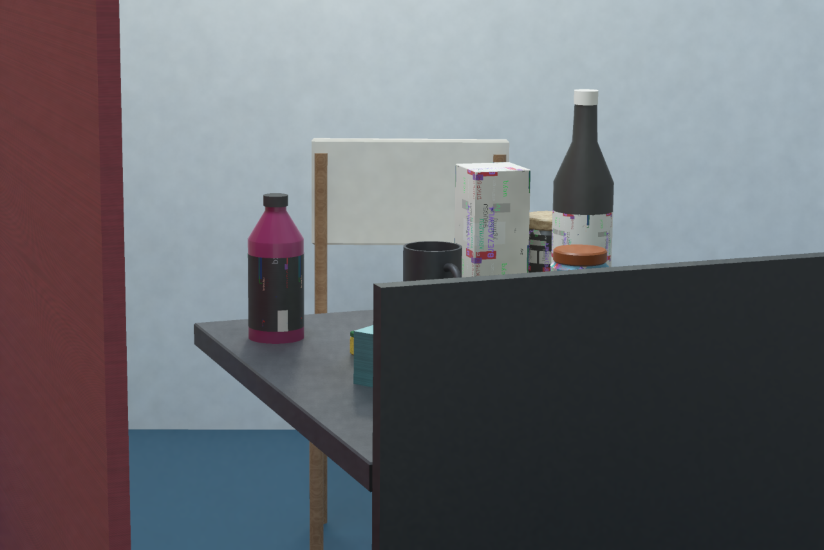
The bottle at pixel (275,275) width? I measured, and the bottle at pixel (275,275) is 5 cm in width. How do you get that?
Actual size ≈ 5.0 cm (from the question)
There's nothing to calculate: the width is 5.0 cm.
